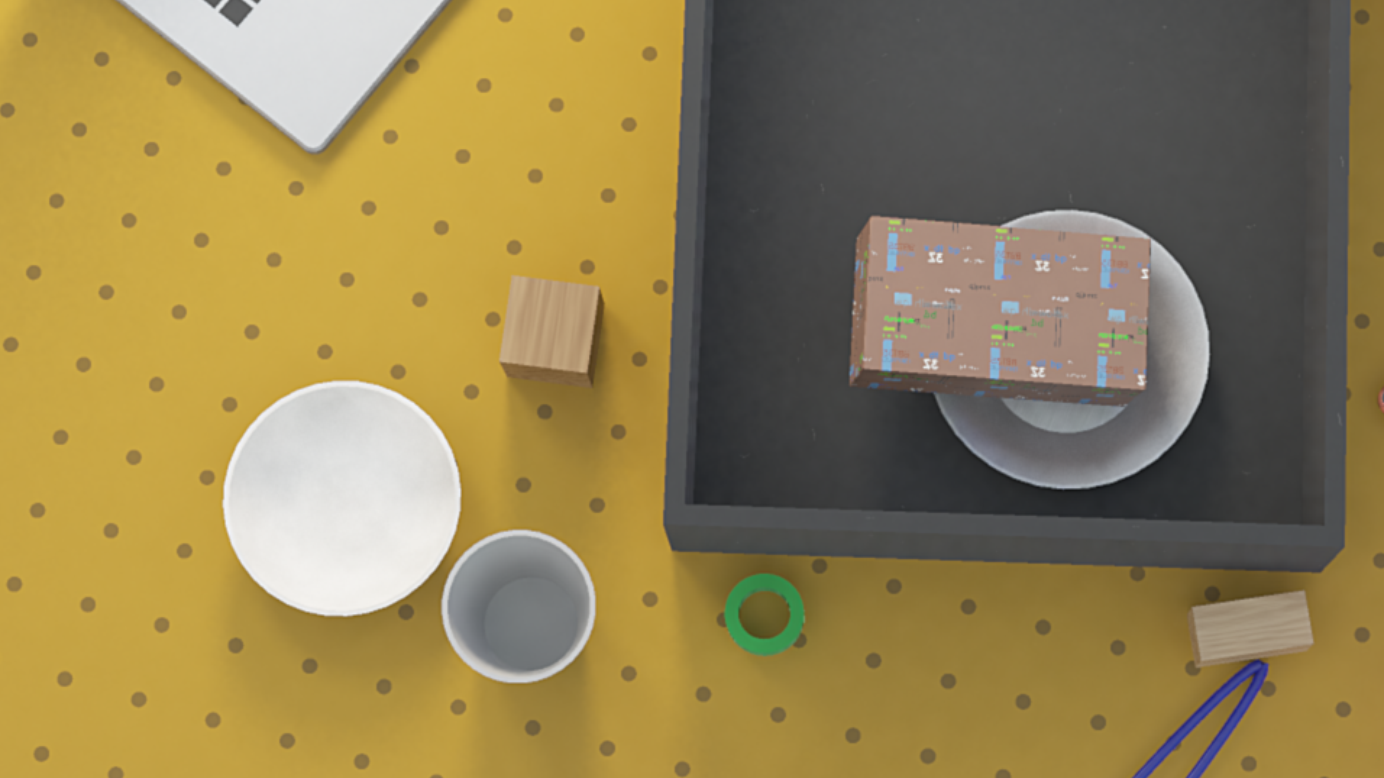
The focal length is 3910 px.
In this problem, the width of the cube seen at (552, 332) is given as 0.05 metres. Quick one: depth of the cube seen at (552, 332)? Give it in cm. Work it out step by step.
Actual span ≈ 5.0 cm, as given
Endpoints: (505, 325), (598, 338)
Span in pixels = √((598 − 505)² + (338 − 325)²) = 94 px
Depth = focal length × actual span ÷ span in pixels = 3910 × 5.0 ÷ 94 = 208.0 cm
